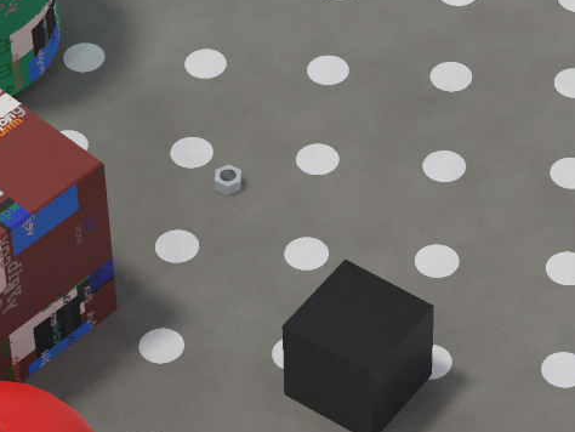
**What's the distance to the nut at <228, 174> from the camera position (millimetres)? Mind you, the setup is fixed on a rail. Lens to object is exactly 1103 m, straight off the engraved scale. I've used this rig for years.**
1103 m can't be right. It looks like about 1103 millimetres.

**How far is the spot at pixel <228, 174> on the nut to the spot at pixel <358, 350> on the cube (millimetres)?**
129 millimetres

